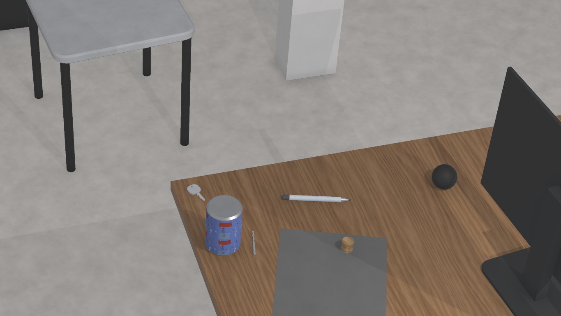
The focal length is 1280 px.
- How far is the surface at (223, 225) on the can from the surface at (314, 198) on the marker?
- Approximately 0.28 m.
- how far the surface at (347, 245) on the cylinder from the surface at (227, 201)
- Approximately 0.27 m.
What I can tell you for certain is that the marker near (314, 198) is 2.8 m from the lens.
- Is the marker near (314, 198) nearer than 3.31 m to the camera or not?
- Yes.
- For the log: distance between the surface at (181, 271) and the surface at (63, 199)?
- Approximately 0.47 m.
